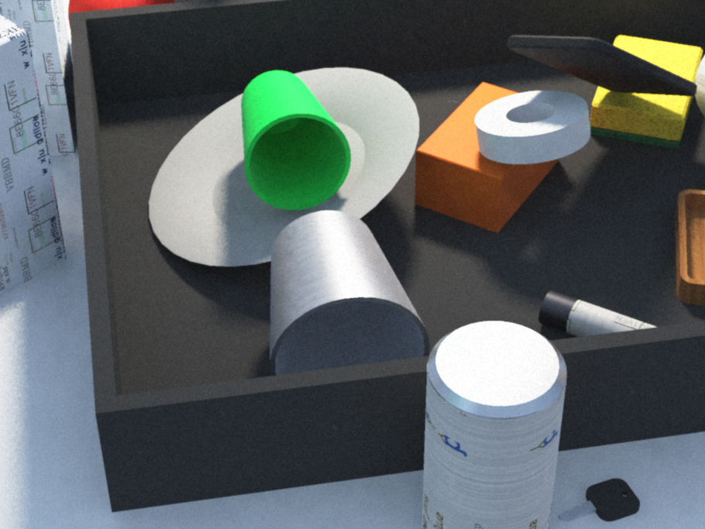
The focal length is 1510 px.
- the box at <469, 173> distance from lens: 961 millimetres.
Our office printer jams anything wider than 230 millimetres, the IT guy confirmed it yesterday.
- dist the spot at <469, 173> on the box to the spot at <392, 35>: 185 millimetres.
